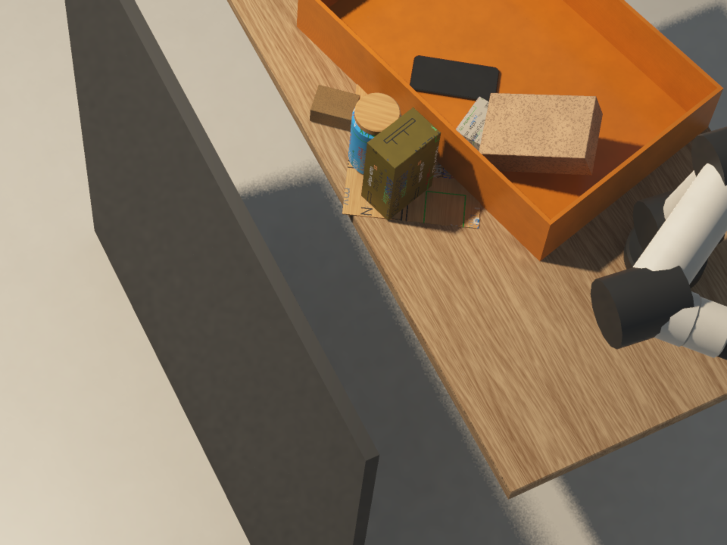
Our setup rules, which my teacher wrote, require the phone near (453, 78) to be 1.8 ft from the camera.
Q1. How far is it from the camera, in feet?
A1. 10.9 ft

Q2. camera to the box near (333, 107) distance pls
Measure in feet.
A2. 10.6 ft

